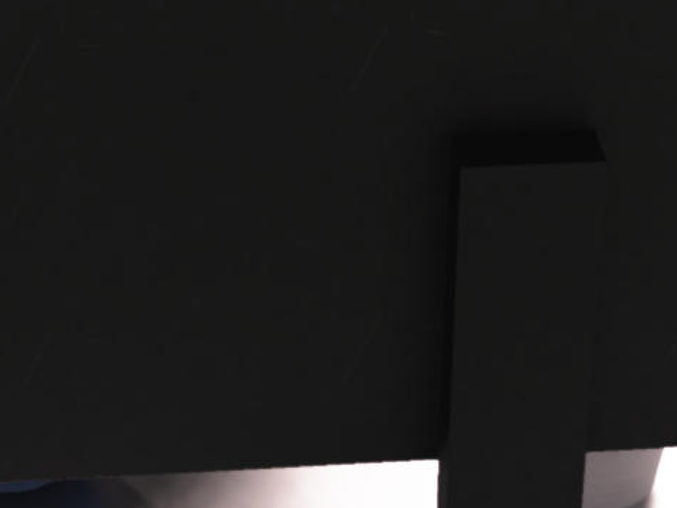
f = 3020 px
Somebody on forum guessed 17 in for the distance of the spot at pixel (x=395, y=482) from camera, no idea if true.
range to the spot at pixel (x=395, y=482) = 56.2 in
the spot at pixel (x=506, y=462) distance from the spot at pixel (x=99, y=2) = 9.8 in
